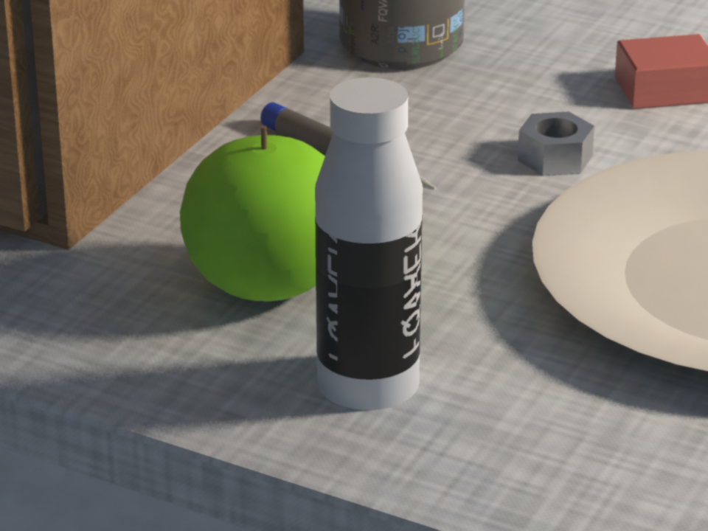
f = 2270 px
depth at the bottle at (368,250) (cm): 88.3
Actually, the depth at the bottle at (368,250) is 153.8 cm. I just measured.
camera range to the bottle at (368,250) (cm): 153.8
